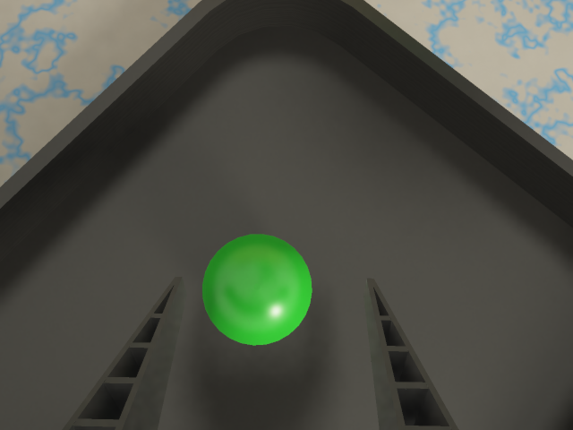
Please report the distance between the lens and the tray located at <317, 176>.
0.223 m.

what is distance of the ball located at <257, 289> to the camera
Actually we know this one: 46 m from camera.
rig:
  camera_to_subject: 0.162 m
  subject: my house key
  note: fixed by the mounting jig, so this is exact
That 46 m doesn't fit this picture. I'd estimate 0.159 m.

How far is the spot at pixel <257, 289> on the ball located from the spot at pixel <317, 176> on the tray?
0.086 m.

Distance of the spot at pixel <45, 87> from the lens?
0.227 m.

